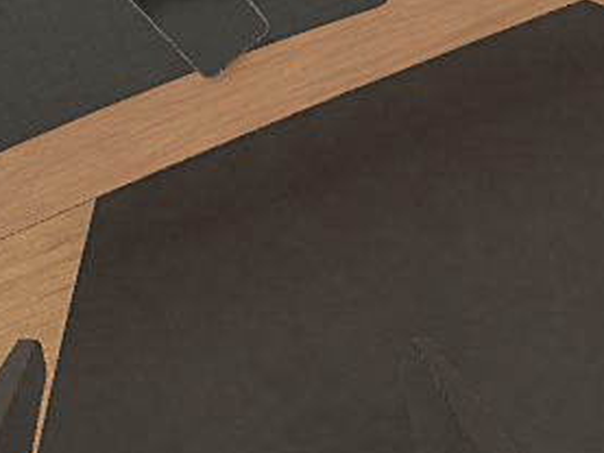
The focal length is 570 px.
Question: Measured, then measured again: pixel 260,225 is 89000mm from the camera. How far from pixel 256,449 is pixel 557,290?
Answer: around 361mm

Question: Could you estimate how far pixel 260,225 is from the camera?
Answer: Roughly 888mm. The 89000mm figure must have the wrong number or unit.

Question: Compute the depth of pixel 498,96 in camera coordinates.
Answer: around 954mm

